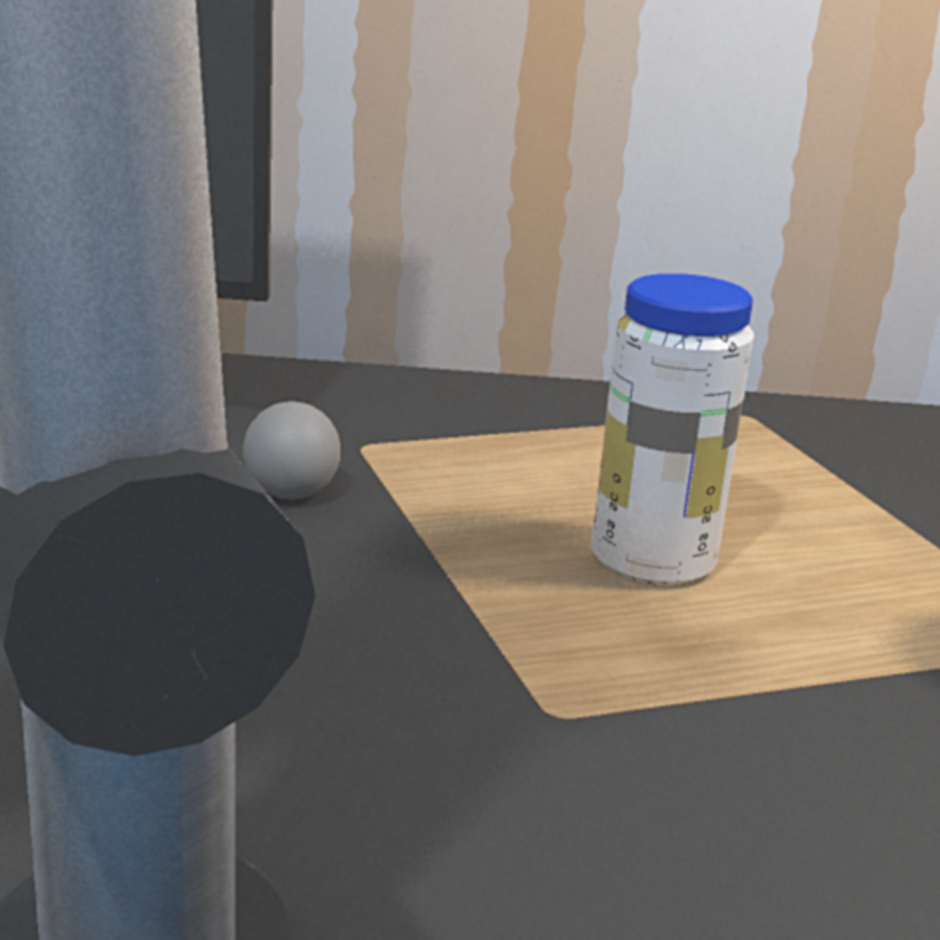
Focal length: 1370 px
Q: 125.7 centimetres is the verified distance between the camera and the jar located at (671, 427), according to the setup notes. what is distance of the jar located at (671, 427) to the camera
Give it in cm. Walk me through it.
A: Distance from the camera = 125.7 cm (given)
Answer: 125.7 cm
